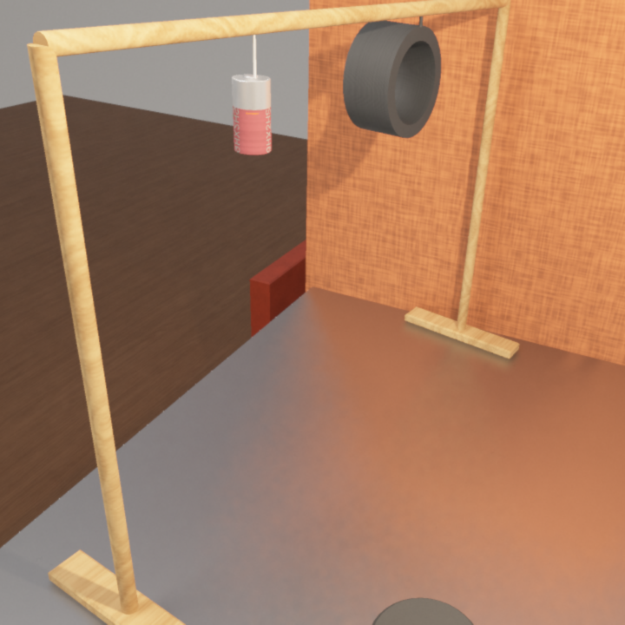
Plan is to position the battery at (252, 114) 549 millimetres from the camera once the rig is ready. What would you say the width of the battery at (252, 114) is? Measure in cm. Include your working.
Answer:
Distance from the camera ~ 48.5 cm
Opposite edges: (234, 114), (270, 114)
Size in the image = 270 - 234 = 36 px
Focal length ~ 710 px
True size = distance from the camera * size in the image / focal length = 48.5 * 36 / 710 = 2.5 cm
